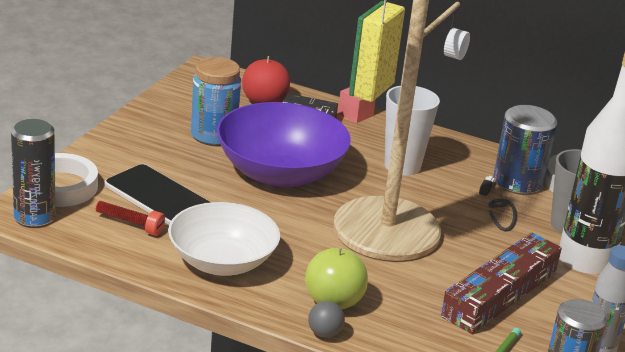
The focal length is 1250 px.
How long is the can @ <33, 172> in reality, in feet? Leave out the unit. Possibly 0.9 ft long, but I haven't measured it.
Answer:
0.5
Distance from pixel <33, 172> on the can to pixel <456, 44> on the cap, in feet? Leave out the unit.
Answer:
1.9
